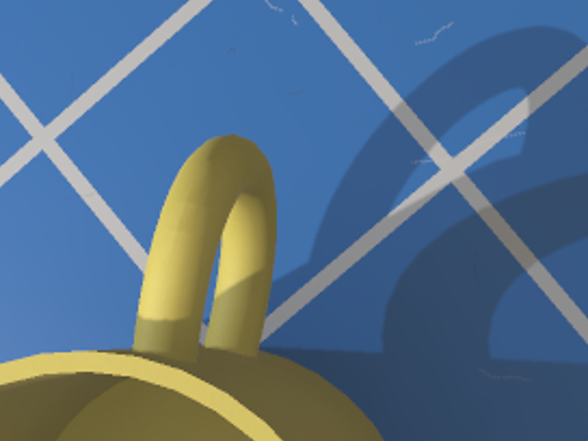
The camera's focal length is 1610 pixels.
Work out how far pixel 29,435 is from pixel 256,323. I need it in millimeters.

47

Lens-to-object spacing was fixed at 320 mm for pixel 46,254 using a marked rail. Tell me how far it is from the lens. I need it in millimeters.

320

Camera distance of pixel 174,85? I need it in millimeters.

318

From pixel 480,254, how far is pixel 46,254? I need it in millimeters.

85

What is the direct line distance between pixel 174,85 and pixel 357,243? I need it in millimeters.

48

